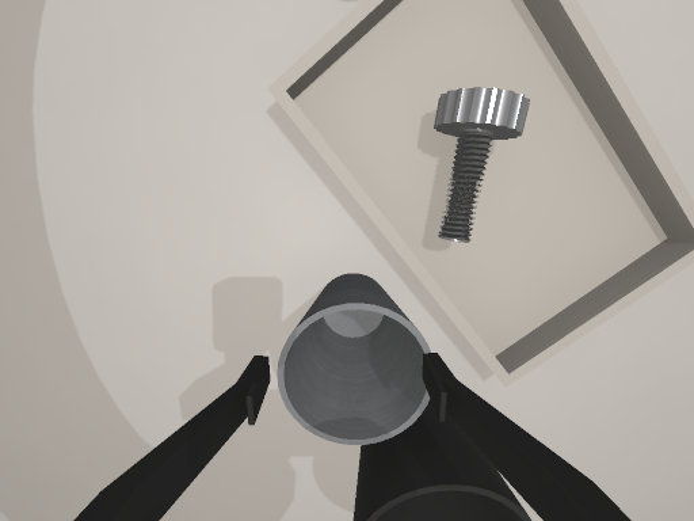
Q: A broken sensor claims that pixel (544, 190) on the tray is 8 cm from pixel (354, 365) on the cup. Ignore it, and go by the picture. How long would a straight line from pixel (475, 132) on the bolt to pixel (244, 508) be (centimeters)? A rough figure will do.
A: about 34 cm
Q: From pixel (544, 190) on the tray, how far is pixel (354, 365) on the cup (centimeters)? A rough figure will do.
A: about 17 cm
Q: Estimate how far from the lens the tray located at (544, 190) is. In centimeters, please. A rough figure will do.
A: about 22 cm
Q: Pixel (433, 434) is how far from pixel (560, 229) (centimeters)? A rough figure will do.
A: about 16 cm
